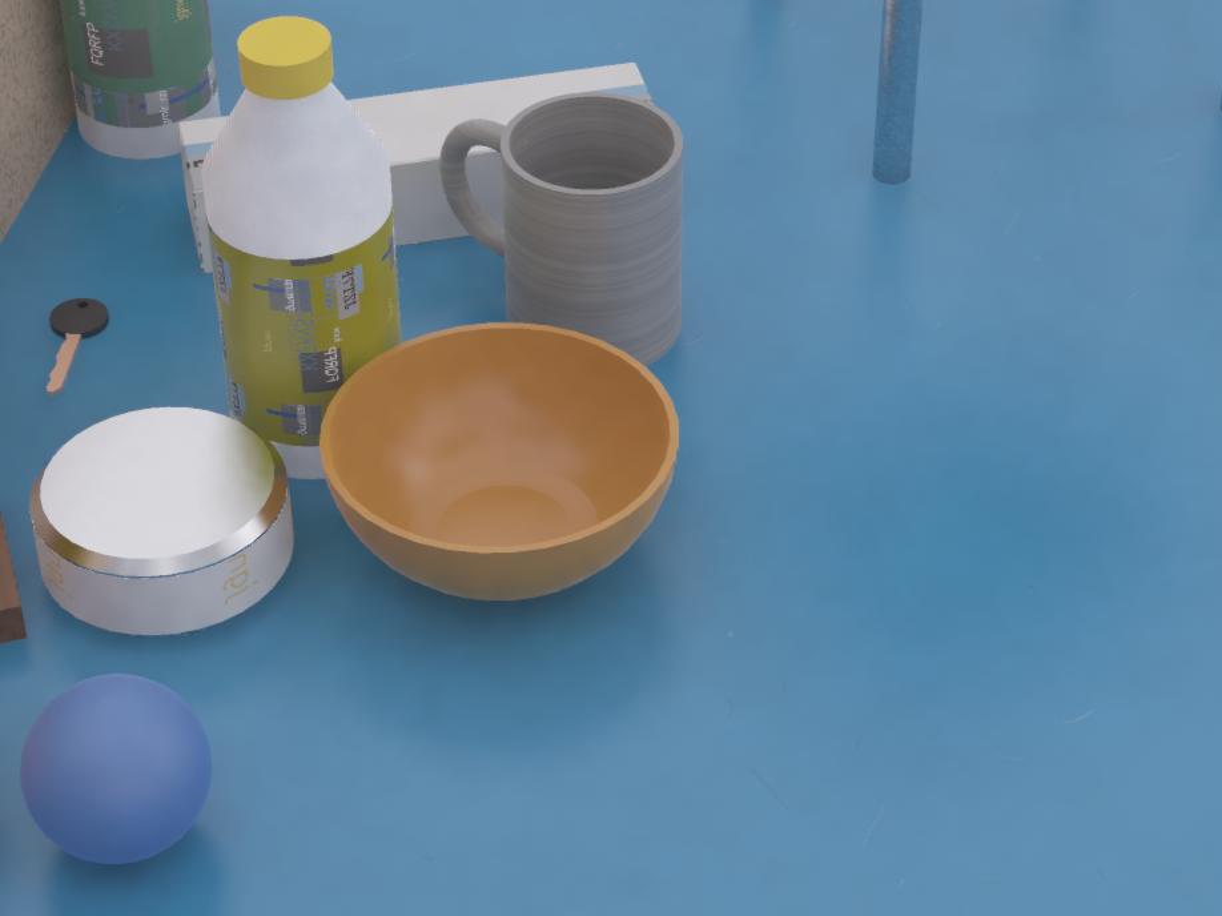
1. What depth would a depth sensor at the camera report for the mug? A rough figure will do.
~100 cm
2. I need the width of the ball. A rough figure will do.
~6 cm
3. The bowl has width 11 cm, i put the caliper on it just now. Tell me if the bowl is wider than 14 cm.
no
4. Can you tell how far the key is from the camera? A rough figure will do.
~101 cm
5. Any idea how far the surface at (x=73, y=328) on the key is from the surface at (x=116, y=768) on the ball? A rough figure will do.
~26 cm
